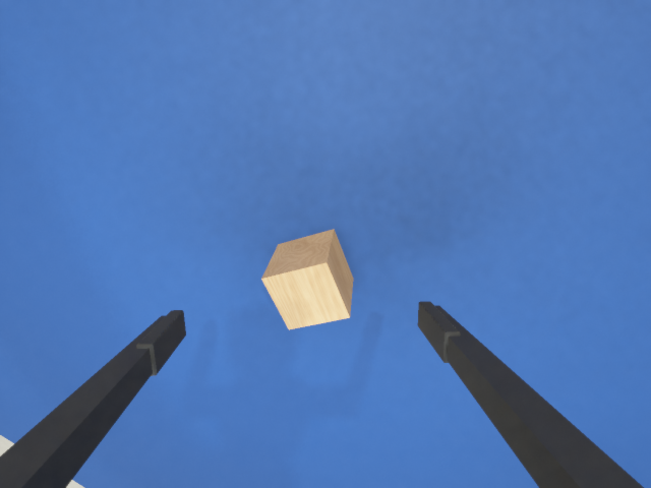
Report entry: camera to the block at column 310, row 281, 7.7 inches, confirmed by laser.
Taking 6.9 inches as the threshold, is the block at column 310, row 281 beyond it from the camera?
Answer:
yep
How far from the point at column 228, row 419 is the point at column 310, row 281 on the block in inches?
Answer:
9.1 inches
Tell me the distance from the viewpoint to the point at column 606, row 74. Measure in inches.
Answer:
6.5 inches
